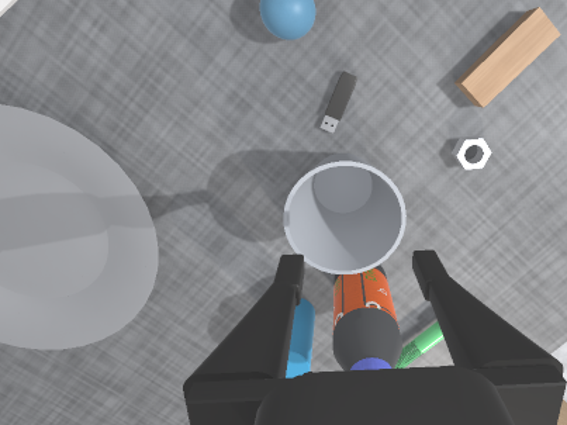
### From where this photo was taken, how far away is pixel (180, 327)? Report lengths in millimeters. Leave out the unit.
384

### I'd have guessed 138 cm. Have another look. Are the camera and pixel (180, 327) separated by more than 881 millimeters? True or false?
False

